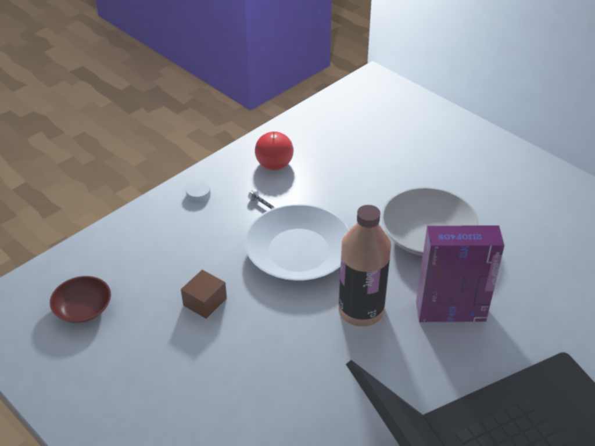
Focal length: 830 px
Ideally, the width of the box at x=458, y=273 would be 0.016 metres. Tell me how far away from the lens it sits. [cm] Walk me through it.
Physical span ≈ 10.2 cm
Edge pixels: (420, 273), (497, 273)
Apparent span = 497 - 420 = 77 px
Depth = focal length * physical span / apparent span = 830 * 10.2 / 77 = 109.9 cm
